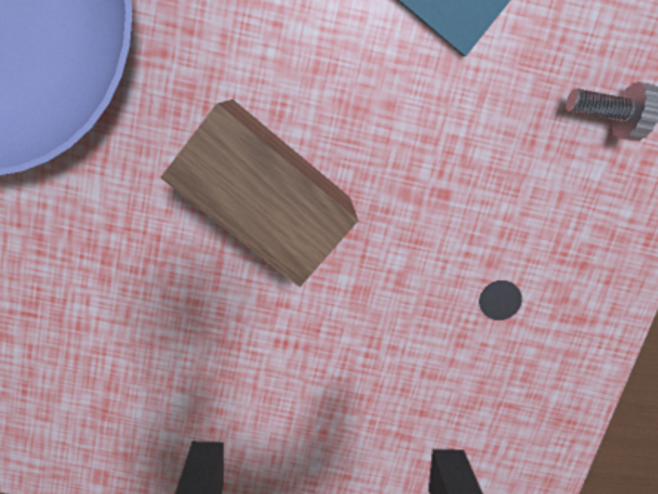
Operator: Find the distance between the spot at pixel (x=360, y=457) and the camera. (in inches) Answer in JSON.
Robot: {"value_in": 14.6}
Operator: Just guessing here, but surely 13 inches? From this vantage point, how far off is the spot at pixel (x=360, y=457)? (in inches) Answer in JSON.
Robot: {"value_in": 14.6}
